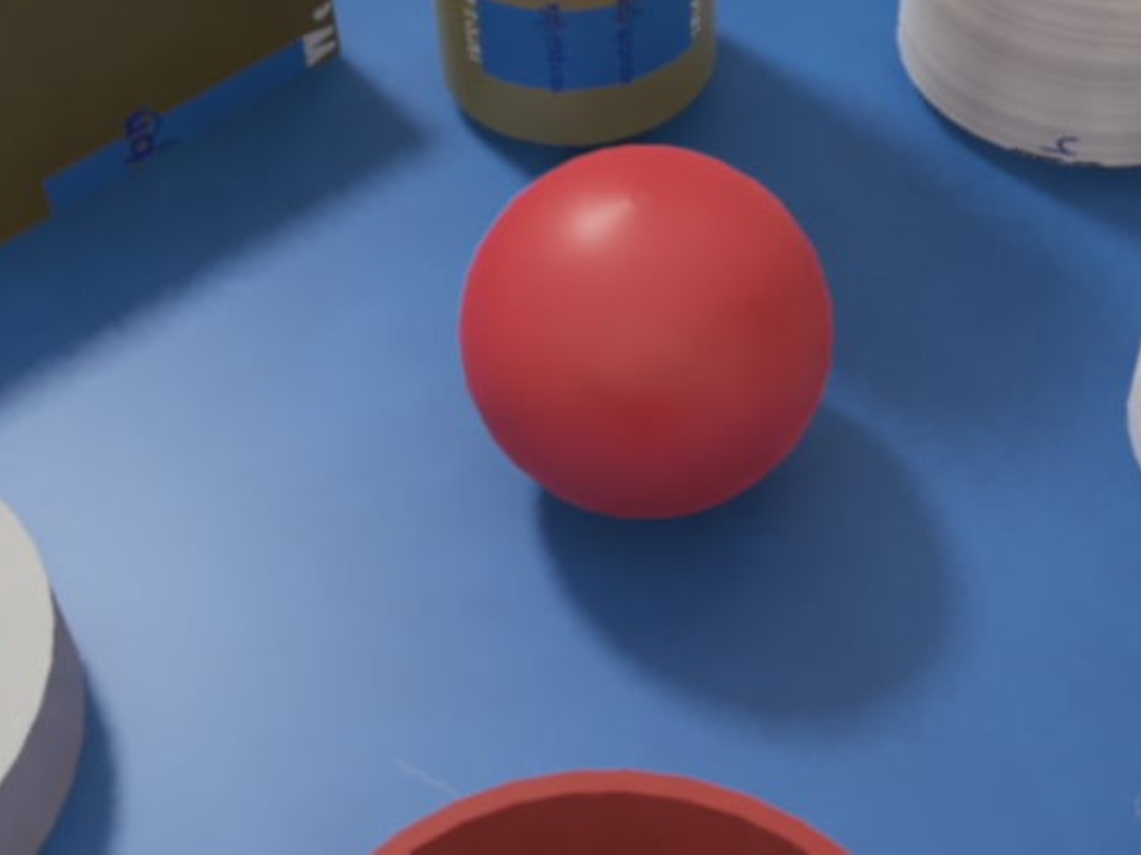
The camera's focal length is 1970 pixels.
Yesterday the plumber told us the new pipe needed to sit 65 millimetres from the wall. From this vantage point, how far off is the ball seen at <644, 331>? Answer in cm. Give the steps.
True size: about 6.4 cm
Edge pixels: (478, 249), (811, 415)
Size in pixels = sqrt((811 - 478)^2 + (415 - 249)^2) = 372 px
Distance from the camera = focal length * true size / size in pixels = 1970 * 6.4 / 372 = 33.9 cm
